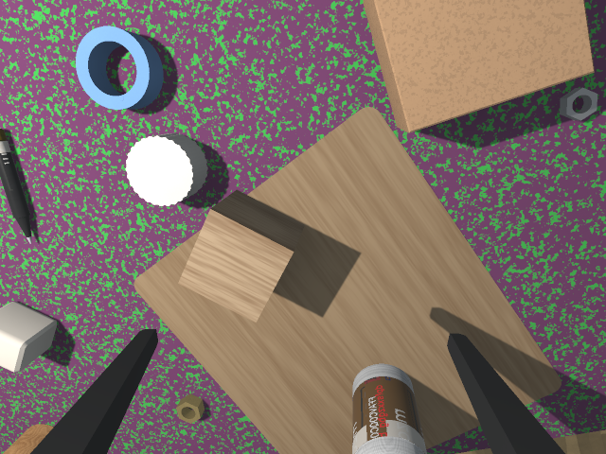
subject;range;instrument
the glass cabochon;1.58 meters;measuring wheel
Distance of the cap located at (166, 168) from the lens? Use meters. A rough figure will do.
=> 0.25 meters.
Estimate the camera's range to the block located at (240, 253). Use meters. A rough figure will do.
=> 0.23 meters.
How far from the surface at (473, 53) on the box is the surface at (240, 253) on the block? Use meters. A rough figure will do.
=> 0.16 meters.
